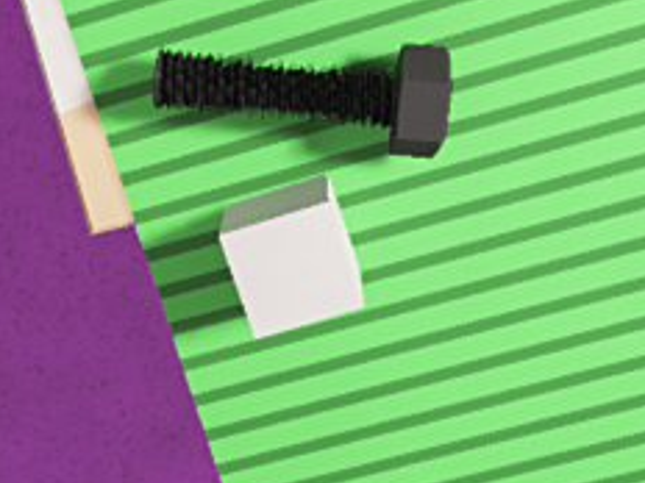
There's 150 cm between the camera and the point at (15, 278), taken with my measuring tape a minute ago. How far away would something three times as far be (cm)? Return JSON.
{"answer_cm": 450}

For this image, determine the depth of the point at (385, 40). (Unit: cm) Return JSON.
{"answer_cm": 50.2}

